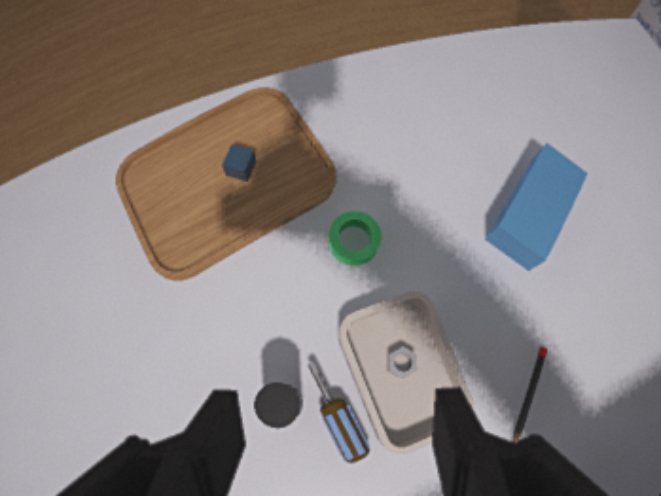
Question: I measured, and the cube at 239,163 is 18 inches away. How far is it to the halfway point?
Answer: 9 inches

